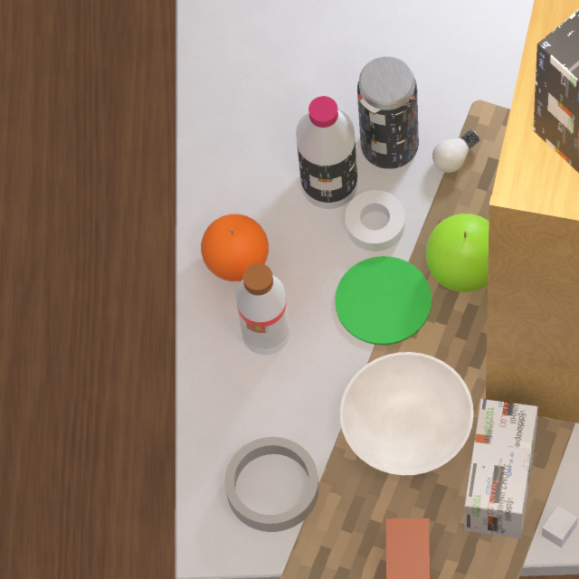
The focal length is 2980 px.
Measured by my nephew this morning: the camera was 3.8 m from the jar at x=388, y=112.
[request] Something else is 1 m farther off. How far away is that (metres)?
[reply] 4.8
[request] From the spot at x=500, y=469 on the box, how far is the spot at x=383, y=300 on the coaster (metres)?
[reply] 0.3
